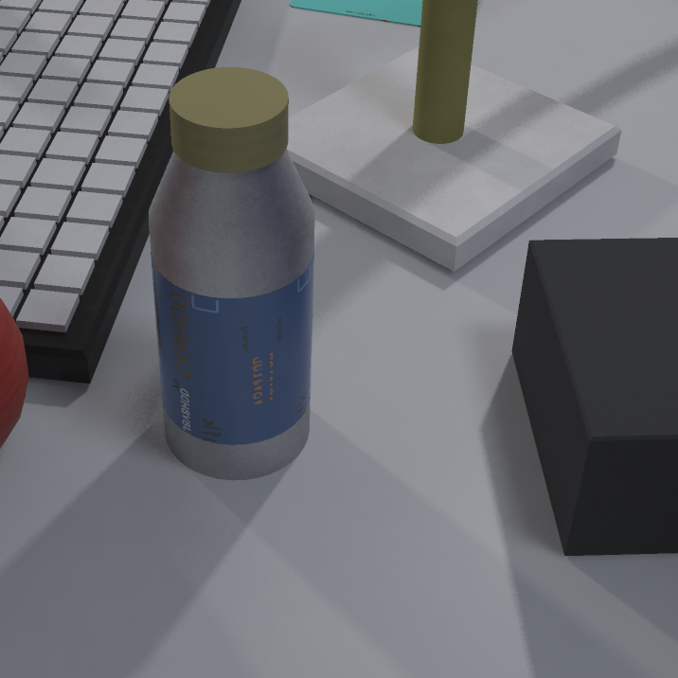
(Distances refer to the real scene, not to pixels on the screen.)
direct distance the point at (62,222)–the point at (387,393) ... 133 mm
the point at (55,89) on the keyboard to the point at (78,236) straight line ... 102 mm
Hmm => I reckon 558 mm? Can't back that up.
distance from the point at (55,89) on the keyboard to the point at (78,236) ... 102 mm
